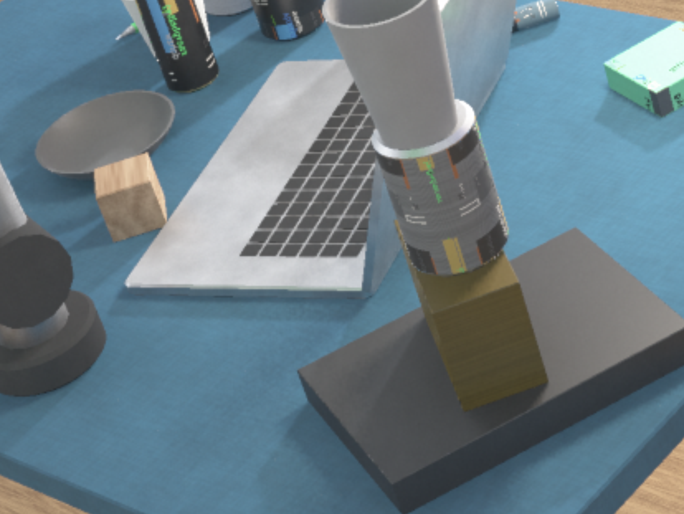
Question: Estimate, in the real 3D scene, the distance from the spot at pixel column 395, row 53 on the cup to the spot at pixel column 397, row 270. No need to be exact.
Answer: 0.4 m

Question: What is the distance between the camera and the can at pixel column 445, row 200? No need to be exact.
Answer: 1.6 m

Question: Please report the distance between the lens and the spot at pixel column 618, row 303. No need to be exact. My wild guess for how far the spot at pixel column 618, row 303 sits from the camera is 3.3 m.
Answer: 1.8 m

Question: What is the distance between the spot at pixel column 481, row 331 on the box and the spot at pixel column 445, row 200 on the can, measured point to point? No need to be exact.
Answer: 0.1 m

